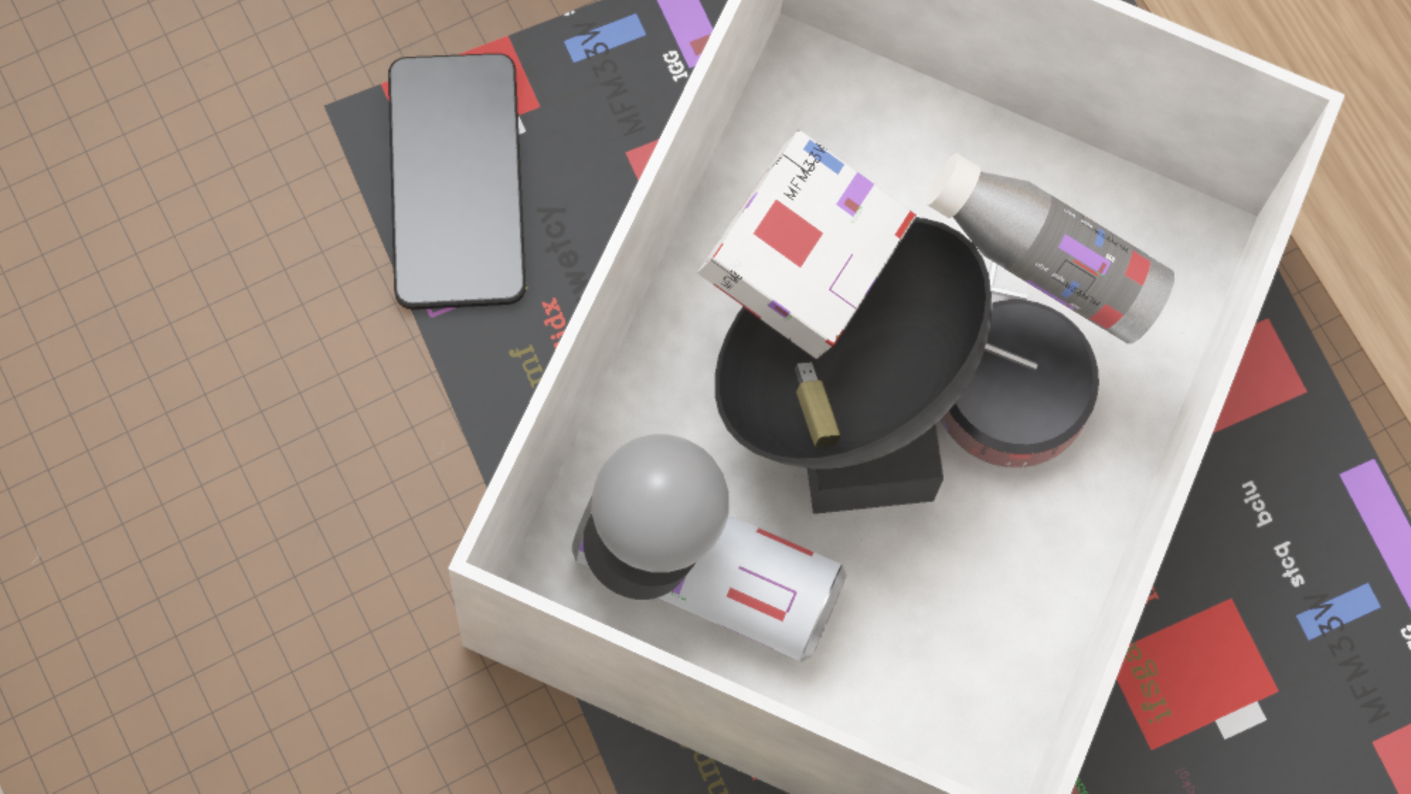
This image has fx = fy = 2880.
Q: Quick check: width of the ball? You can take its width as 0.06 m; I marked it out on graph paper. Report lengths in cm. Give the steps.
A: Actual size ≈ 6.0 cm (as stated)
No estimate is needed, so the answer is 6.0 cm.
